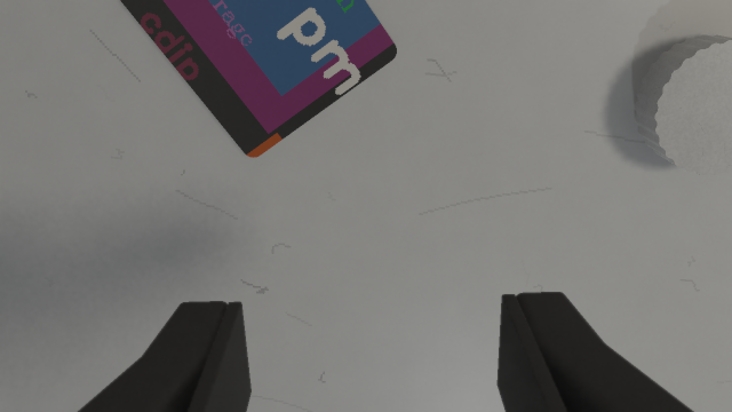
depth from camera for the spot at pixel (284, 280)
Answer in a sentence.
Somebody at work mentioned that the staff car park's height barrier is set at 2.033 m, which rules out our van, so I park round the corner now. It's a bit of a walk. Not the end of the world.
The depth at the spot at pixel (284, 280) is 0.212 m.
